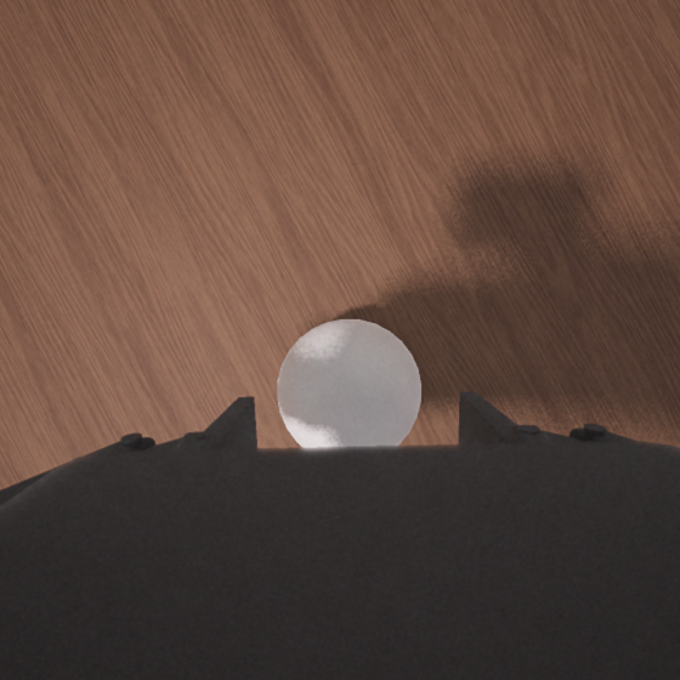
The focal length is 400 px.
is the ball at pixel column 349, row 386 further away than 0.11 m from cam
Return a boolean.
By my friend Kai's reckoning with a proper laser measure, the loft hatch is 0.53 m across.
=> true
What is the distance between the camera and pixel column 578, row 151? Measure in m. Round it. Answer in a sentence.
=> The camera is separated from pixel column 578, row 151 by 0.22 m.
